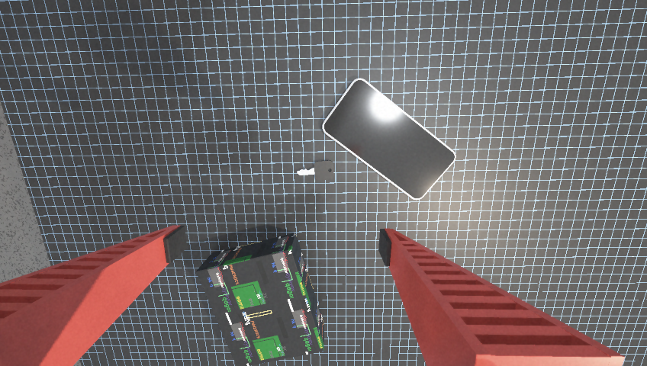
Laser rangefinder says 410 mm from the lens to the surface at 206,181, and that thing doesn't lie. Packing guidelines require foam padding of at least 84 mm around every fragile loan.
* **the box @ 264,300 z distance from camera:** 393 mm
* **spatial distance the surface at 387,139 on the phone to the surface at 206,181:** 289 mm
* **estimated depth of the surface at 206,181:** 410 mm
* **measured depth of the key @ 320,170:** 397 mm
